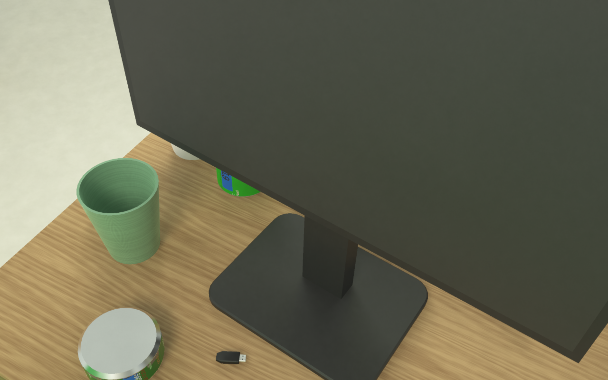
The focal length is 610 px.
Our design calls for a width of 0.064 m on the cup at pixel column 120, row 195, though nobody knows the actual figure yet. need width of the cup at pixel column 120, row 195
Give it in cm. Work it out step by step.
Distance ≈ 68.1 cm
Edge pixels: (95, 228), (159, 190)
Apparent size = √((159 − 95)² + (228 − 190)²) = 74 px
Physical size = distance × apparent size ÷ focal length = 68.1 × 74 ÷ 610 = 8.3 cm
